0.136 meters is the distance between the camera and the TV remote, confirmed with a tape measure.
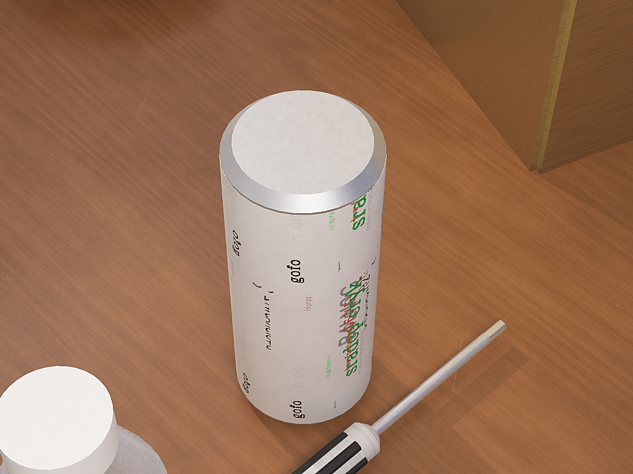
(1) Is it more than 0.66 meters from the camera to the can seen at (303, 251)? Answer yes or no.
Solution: No.
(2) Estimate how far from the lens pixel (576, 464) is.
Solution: 0.483 meters.
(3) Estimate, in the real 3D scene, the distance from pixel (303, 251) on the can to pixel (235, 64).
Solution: 0.233 meters.
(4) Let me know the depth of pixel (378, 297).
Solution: 0.532 meters.
